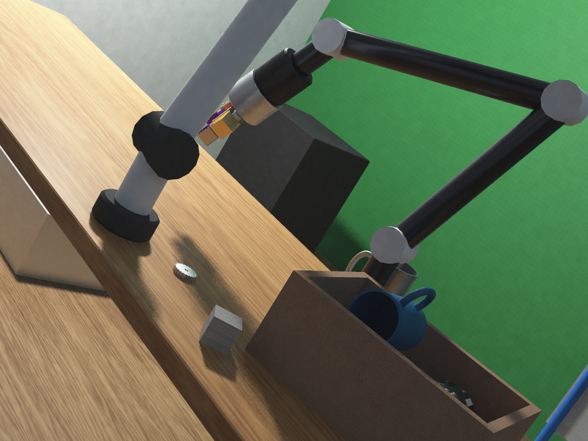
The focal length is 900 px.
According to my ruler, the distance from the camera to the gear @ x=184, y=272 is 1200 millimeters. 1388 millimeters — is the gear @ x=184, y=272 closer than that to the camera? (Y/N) Y
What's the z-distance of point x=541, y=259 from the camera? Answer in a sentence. Relative to the camera, point x=541, y=259 sits at a depth of 4235 millimeters.
